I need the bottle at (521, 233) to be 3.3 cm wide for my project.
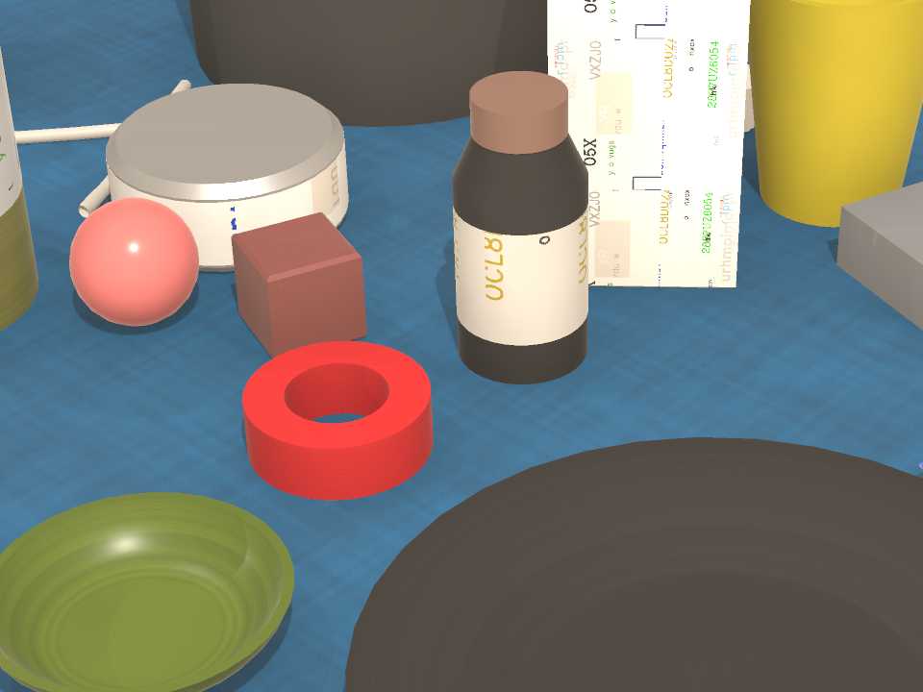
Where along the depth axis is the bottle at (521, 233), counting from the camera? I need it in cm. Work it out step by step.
Actual size: about 4.1 cm
Edges: (454, 227), (587, 227)
Size in pixels = 587 - 454 = 133 px
Focal length: about 2080 px
Distance from the camera = focal length * actual size / size in pixels = 2080 * 4.1 / 133 = 64.1 cm
